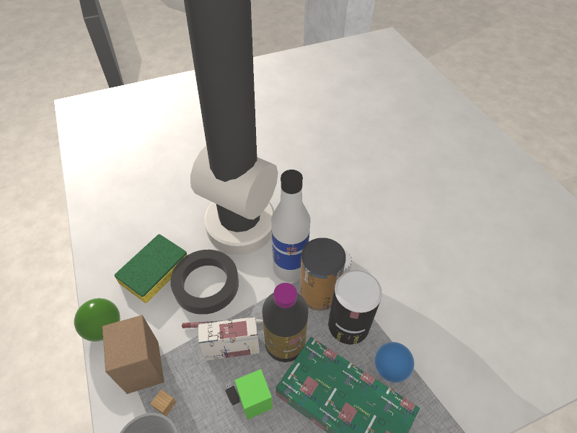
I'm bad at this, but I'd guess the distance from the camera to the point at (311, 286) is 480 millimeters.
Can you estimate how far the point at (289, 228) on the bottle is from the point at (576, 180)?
Approx. 1777 millimeters.
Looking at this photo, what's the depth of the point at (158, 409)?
Approx. 596 millimeters.
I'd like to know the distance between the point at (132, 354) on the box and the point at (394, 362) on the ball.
Approx. 356 millimeters.
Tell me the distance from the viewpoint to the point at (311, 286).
Approx. 653 millimeters.
